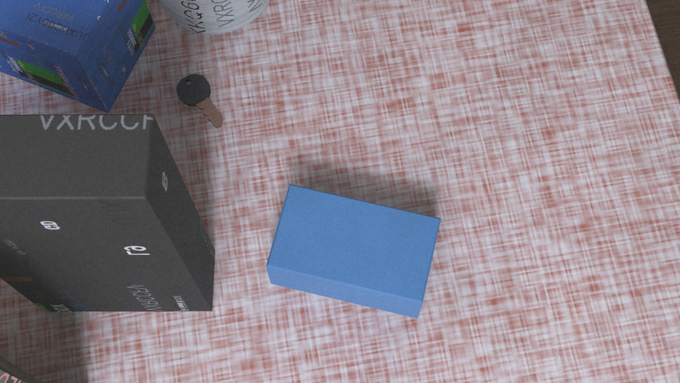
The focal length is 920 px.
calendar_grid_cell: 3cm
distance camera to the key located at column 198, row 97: 57cm
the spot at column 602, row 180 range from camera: 55cm
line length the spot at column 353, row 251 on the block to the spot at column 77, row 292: 15cm
